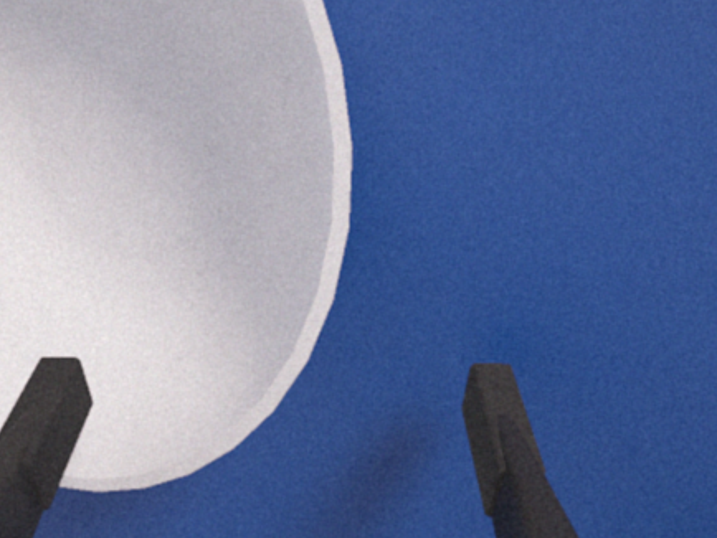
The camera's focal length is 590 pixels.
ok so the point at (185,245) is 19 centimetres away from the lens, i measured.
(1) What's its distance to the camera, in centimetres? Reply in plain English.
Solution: I'll go with the given 19 cm.
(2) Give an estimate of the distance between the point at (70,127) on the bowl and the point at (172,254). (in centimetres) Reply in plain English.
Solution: It comes to 5.6 cm.
